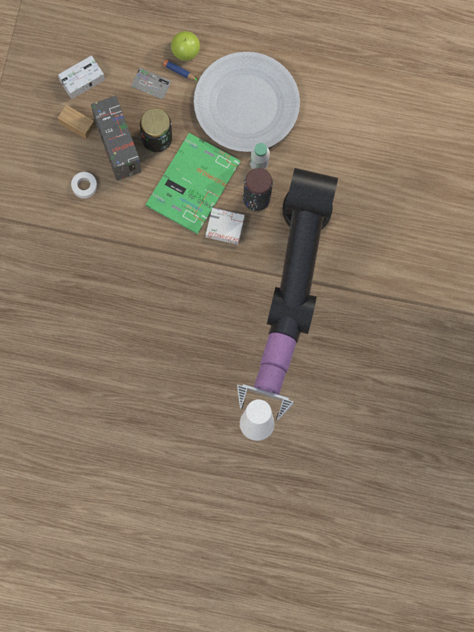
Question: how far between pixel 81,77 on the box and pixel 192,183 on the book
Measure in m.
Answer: about 0.38 m

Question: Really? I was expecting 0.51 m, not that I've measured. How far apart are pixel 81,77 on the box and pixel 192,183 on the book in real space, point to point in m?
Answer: about 0.38 m

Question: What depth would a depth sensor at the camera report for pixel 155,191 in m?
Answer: about 3.39 m

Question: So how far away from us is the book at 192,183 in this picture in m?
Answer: about 3.4 m

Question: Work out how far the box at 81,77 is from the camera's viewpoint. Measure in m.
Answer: about 3.42 m

